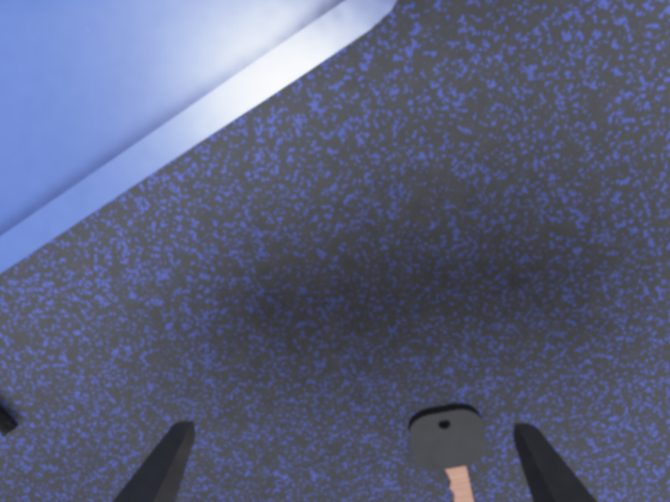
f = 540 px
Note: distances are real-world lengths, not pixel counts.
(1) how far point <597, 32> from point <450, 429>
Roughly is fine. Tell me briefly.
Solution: Straight-line distance, point <597, 32> to point <450, 429>: 0.12 m.
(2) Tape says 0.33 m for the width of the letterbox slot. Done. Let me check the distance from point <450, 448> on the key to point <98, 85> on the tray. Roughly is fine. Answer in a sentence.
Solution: As the crow flies, point <450, 448> on the key to point <98, 85> on the tray is 0.15 m.
